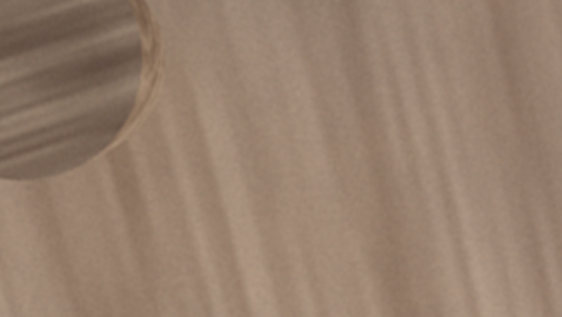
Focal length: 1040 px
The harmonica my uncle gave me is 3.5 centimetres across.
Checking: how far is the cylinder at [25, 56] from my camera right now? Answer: Approximately 11.9 centimetres.
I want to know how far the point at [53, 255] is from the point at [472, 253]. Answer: Estimated: 6.3 centimetres.
